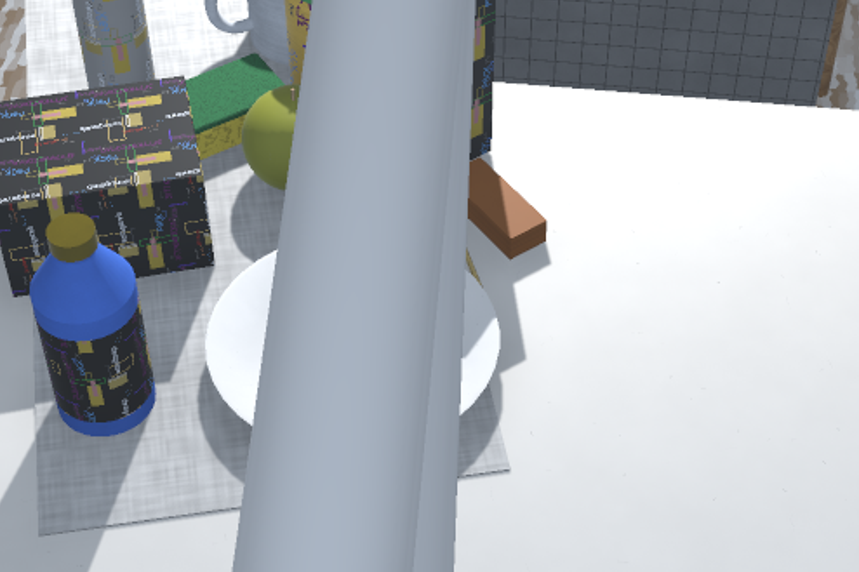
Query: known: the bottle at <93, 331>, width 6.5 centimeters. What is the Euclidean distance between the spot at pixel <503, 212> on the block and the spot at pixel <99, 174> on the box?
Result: 29.1 centimeters
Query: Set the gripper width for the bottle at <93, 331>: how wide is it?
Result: 6.5 centimeters
